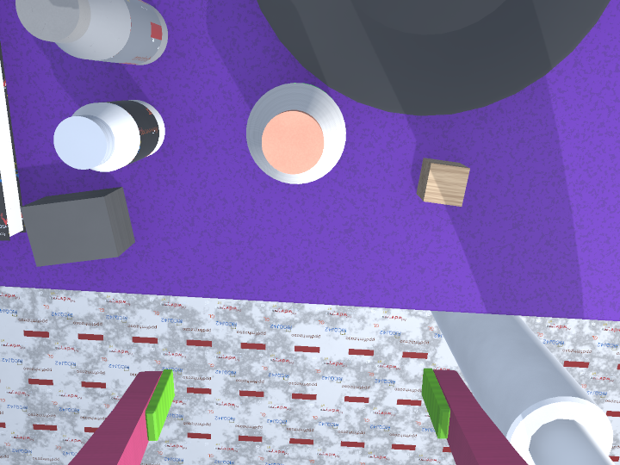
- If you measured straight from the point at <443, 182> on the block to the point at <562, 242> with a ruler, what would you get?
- 4.7 in
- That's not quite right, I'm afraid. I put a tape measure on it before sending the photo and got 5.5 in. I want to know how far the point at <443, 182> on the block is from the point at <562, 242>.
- 5.5 in
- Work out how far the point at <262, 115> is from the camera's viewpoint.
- 12.8 in
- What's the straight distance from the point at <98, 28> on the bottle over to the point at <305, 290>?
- 11.1 in
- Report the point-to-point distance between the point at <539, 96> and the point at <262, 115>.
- 10.2 in
